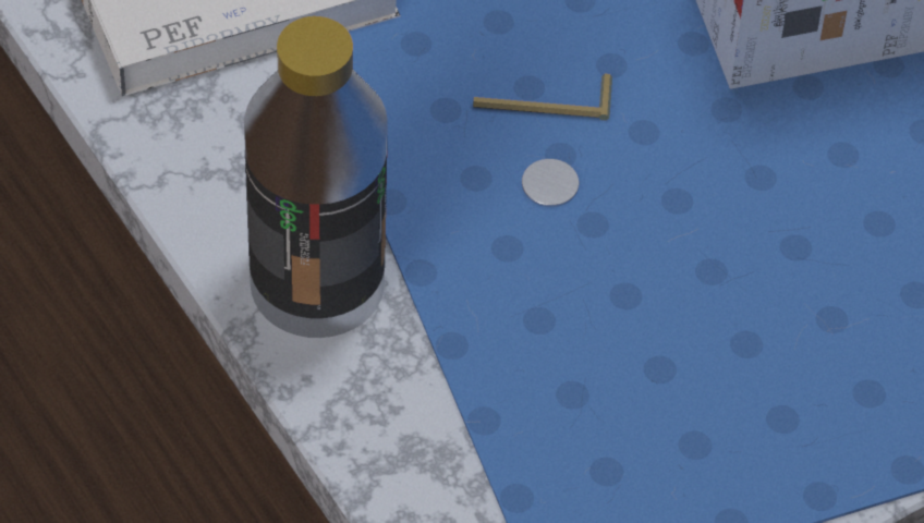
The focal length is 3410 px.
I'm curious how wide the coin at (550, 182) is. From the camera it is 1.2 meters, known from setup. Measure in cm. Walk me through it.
Depth ≈ 120.0 cm (given)
Edge pixels: (522, 183), (578, 183)
Apparent size = 578 - 522 = 56 px
True size = depth * apparent size / focal length = 120.0 * 56 / 3410 = 2.0 cm
